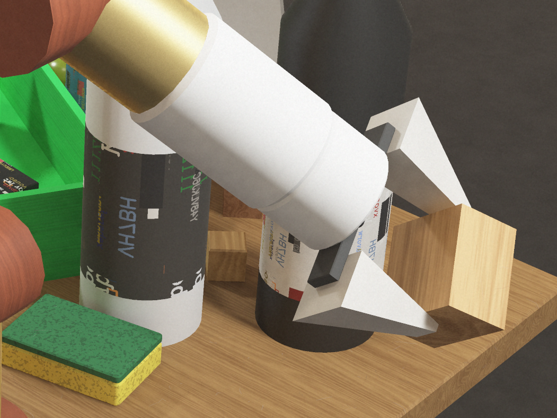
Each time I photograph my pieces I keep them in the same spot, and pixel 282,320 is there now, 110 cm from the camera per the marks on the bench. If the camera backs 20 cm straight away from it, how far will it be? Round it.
That comes to 130 cm.
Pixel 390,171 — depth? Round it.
The camera is separated from pixel 390,171 by 76 cm.
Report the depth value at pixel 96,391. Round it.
In camera coordinates, pixel 96,391 has a depth of 105 cm.
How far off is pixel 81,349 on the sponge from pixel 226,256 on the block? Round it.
Going straight from pixel 226,256 on the block to pixel 81,349 on the sponge covers 13 cm.
